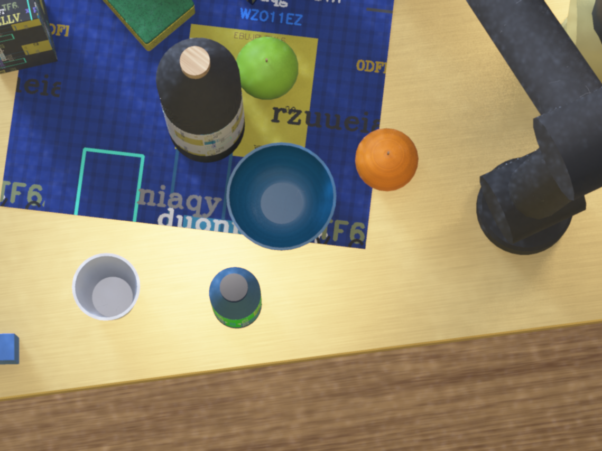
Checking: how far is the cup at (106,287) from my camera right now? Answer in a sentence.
The camera is separated from the cup at (106,287) by 2.49 m.
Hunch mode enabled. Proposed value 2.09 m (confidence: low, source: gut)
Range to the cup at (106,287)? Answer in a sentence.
Relative to the camera, the cup at (106,287) sits at a depth of 2.49 m.
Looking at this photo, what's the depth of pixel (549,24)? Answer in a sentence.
The camera sees pixel (549,24) at a depth of 2.05 m.
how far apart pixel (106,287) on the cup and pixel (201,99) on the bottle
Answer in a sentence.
Between pixel (106,287) on the cup and pixel (201,99) on the bottle, the distance is 0.32 m.
